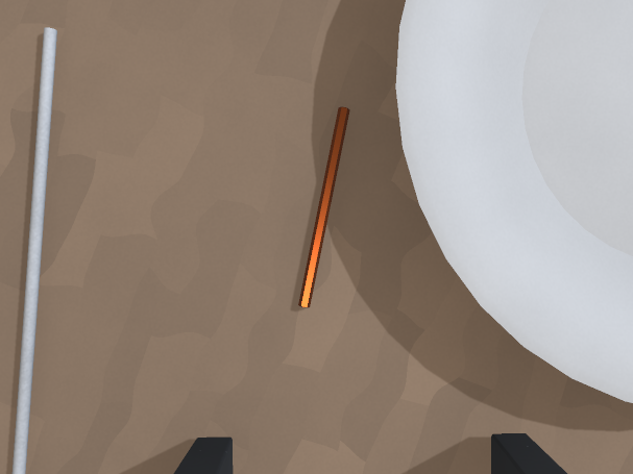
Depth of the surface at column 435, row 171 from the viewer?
I'd say 13.1 centimetres.
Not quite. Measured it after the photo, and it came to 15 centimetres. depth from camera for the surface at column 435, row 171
From what you told me, 15 centimetres.
